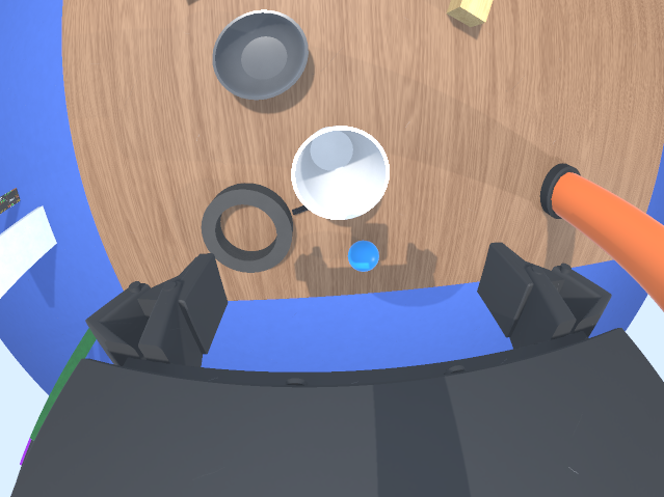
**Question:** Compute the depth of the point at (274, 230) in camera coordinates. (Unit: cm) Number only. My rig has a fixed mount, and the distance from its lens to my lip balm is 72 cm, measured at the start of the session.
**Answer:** 35.3

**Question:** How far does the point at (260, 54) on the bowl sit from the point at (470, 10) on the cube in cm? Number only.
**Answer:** 22.9

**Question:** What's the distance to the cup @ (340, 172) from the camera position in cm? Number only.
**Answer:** 30.6

